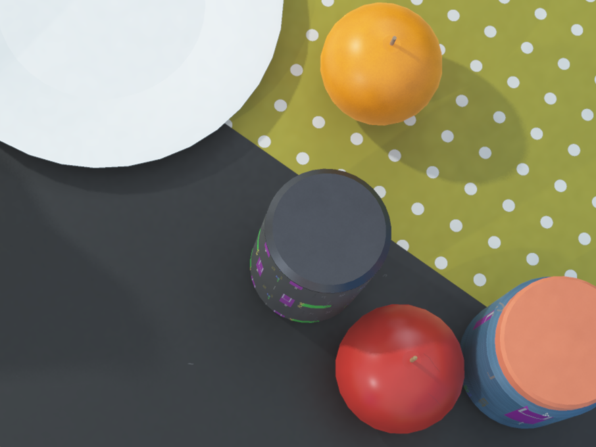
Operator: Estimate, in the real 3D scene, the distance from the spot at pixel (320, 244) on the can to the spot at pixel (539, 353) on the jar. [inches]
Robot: 5.6
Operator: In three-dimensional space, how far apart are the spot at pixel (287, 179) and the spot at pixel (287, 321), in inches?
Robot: 3.8
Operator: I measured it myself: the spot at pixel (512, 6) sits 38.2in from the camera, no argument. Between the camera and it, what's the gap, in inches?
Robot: 38.2
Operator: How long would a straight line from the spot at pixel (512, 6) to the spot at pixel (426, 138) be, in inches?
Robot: 4.8
